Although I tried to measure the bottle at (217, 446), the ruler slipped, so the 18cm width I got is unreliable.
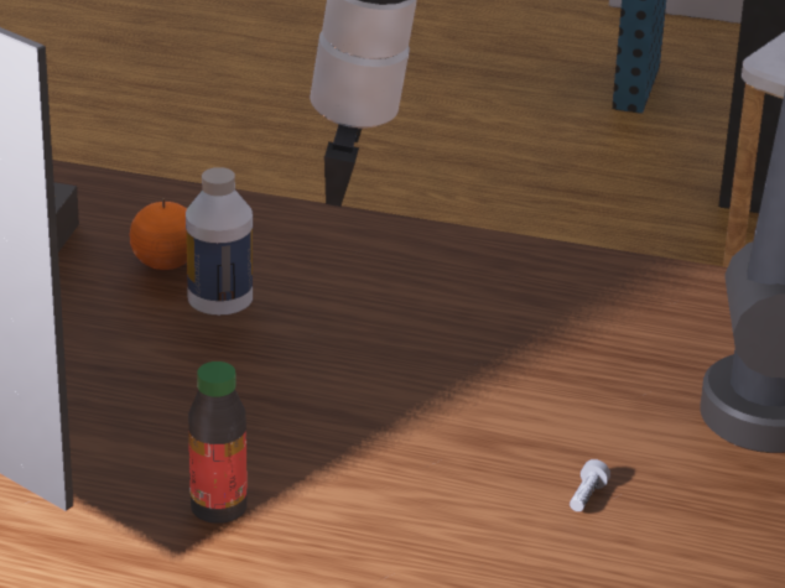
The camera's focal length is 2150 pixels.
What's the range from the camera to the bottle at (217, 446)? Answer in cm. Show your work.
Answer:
Physical size ≈ 4.4 cm
Opposite edges: (190, 442), (245, 442)
Apparent size = 245 - 190 = 55 px
Depth = focal length * physical size / apparent size = 2150 * 4.4 / 55 = 172.0 cm
